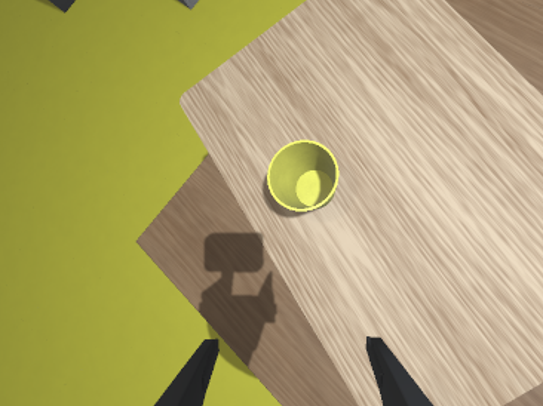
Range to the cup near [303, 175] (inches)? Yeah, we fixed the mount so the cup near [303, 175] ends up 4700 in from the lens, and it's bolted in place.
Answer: Roughly 18 in. The 4700 in figure must have the wrong number or unit.
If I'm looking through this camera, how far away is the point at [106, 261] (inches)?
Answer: ~51 in
